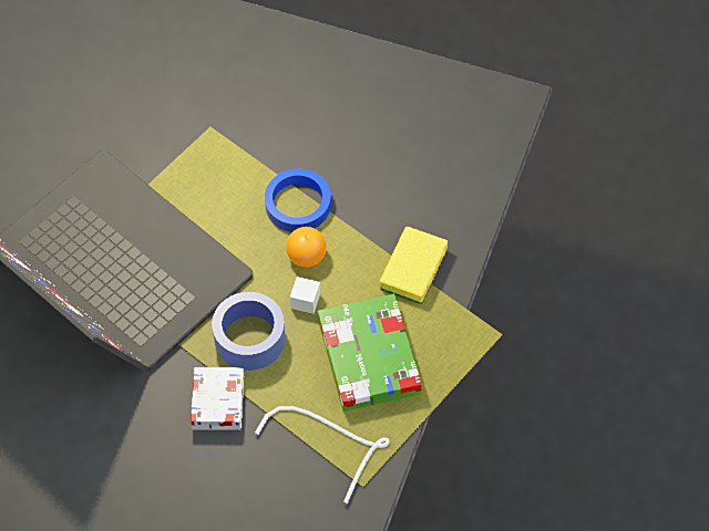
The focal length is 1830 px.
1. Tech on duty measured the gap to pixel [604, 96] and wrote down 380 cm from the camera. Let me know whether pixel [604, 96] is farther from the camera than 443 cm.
No
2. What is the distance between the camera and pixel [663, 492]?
The depth is 334 cm.
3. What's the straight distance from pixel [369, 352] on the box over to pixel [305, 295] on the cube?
Straight line: 13 cm.
